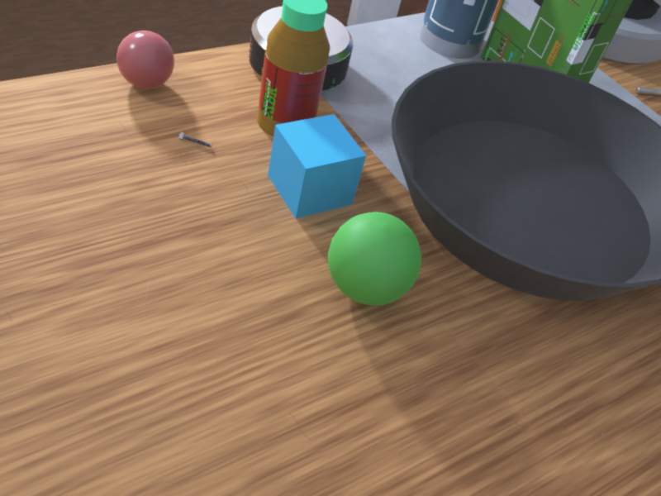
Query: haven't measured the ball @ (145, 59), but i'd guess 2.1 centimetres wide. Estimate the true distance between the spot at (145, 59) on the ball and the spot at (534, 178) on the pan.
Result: About 30.9 centimetres
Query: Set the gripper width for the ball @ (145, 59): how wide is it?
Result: About 4.1 centimetres
